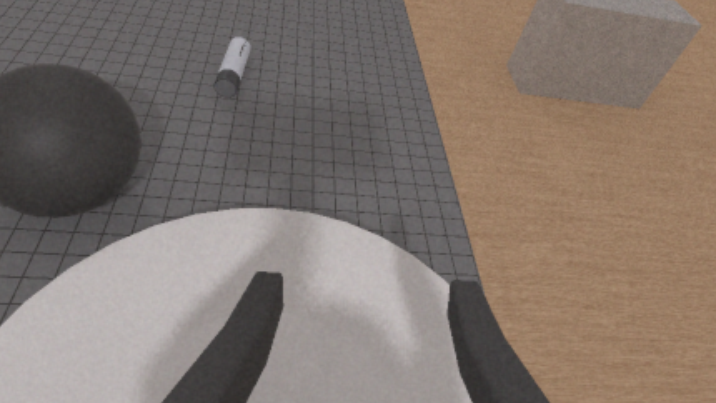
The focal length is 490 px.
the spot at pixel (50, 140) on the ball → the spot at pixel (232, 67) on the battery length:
0.14 m
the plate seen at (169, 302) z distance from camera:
0.203 m
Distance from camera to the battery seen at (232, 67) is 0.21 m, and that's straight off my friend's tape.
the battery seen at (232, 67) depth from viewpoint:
0.21 m
